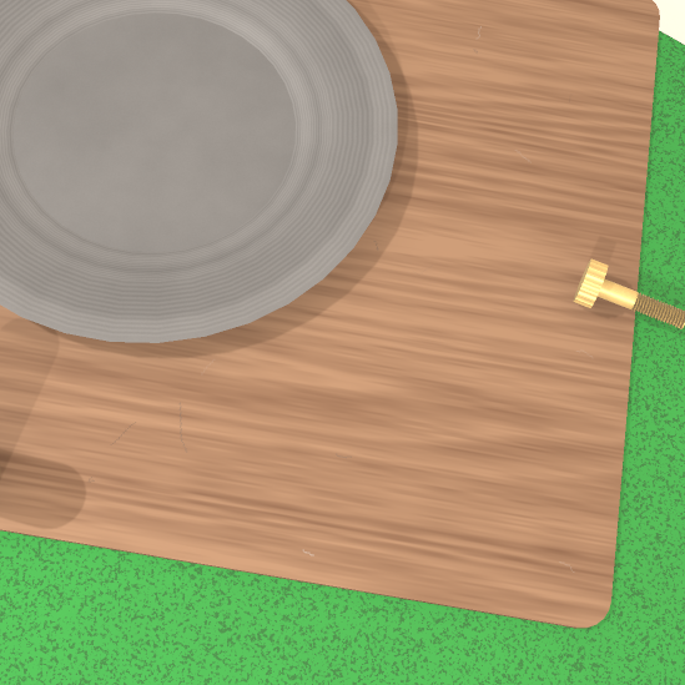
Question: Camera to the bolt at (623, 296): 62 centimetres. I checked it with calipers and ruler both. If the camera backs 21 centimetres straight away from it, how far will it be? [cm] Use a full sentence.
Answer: That comes to 83 centimetres.

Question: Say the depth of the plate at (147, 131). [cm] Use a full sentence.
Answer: The distance between the lens and the plate at (147, 131) is 66.3 centimetres.

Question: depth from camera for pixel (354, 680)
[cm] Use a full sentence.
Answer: Pixel (354, 680) has a depth from the camera of 55.9 centimetres.

